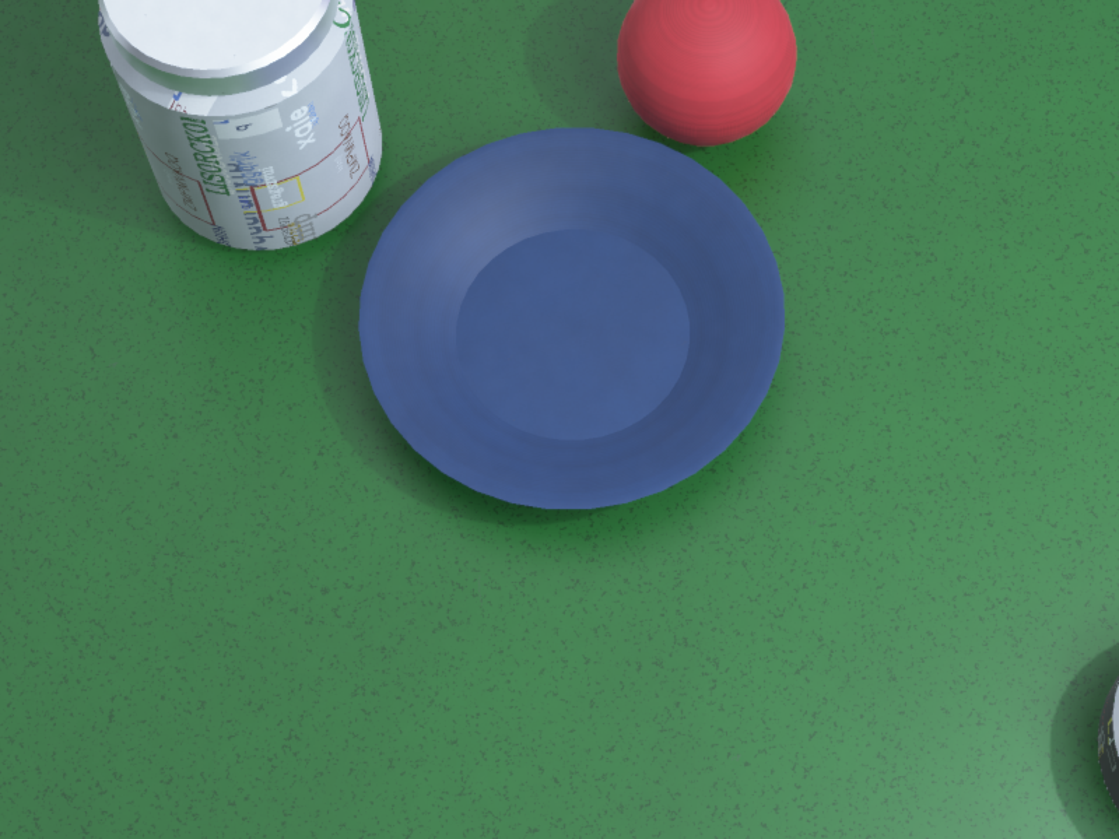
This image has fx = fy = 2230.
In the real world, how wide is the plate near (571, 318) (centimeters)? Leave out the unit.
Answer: 15.2
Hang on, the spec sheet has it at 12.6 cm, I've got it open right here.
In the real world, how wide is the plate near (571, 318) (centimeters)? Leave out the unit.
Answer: 12.6
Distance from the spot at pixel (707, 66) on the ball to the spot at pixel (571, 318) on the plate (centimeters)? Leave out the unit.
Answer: 8.6
